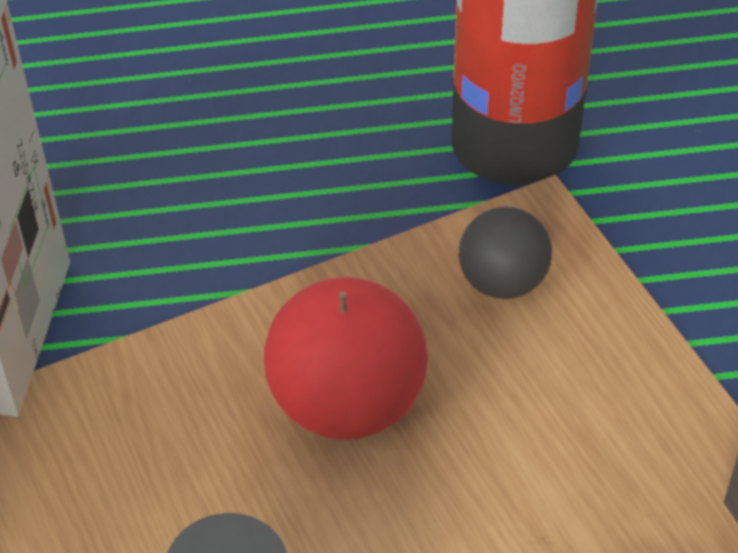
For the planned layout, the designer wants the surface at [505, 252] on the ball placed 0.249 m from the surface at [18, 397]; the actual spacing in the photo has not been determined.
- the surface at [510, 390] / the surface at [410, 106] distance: 0.177 m.
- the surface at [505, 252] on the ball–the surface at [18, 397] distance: 0.213 m.
